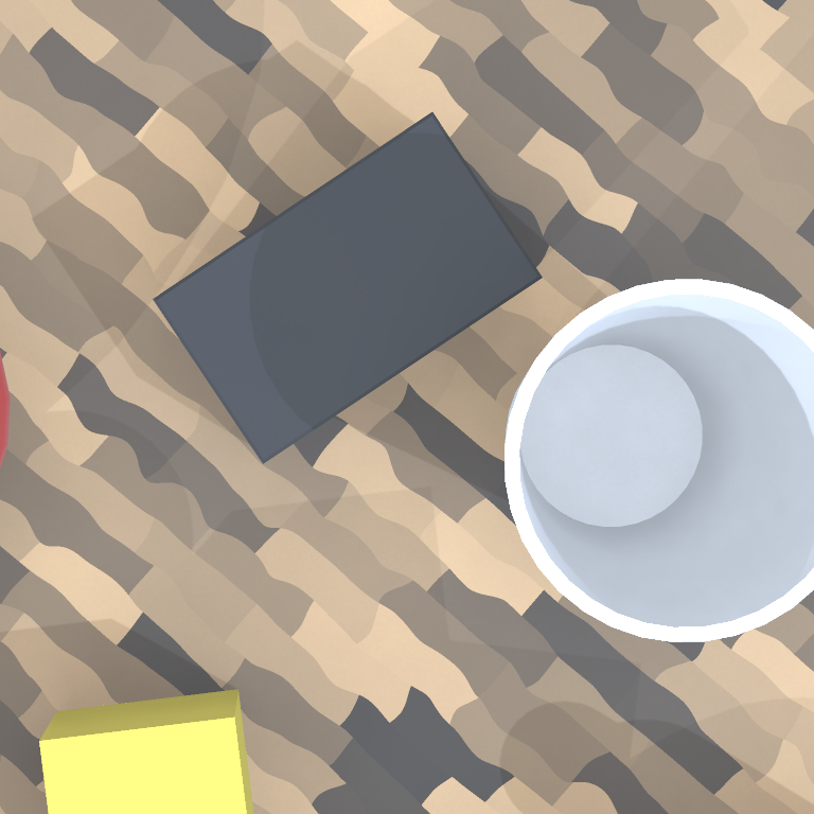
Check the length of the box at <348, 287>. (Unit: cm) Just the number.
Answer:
7.6
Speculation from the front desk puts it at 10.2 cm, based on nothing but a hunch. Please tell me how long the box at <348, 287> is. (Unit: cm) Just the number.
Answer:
7.6
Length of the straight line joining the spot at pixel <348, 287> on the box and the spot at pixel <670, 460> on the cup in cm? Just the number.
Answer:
9.9
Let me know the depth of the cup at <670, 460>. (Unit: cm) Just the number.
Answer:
57.8
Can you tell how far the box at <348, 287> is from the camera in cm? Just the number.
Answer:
53.8
